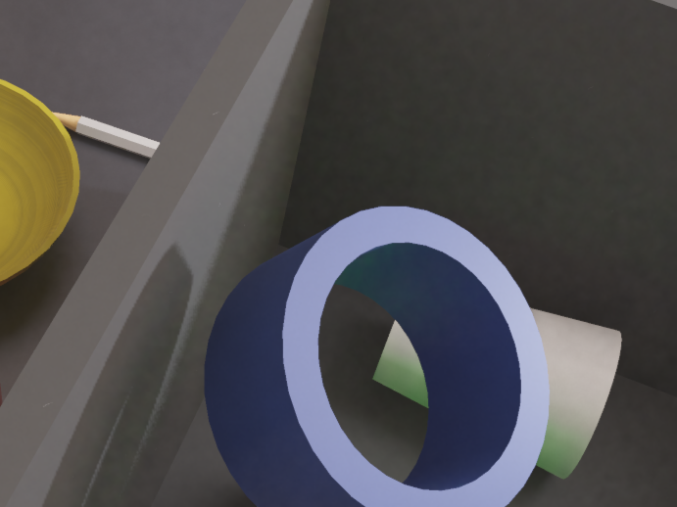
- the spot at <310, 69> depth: 504 mm
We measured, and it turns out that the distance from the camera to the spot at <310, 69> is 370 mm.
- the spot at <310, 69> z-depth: 370 mm
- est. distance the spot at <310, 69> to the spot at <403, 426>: 129 mm
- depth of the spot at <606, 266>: 405 mm
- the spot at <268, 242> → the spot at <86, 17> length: 152 mm
